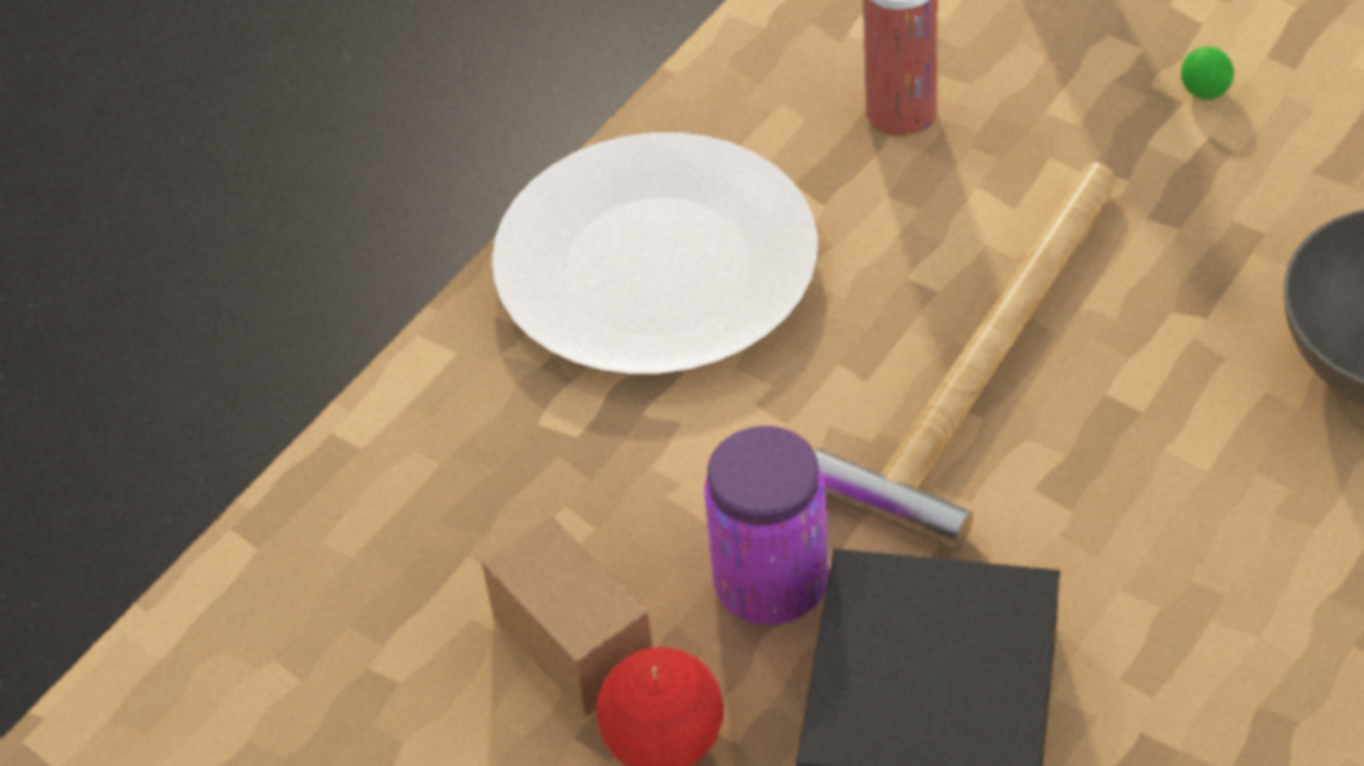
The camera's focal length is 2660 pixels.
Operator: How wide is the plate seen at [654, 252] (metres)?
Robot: Approx. 0.22 metres.
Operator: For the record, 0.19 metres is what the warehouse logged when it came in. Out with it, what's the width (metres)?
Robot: 0.19 metres.
